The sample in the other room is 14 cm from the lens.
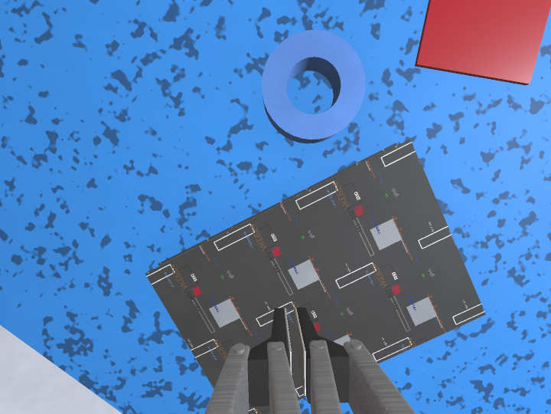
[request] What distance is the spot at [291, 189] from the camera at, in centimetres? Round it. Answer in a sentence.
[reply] The distance between the lens and the spot at [291, 189] is 17 cm.
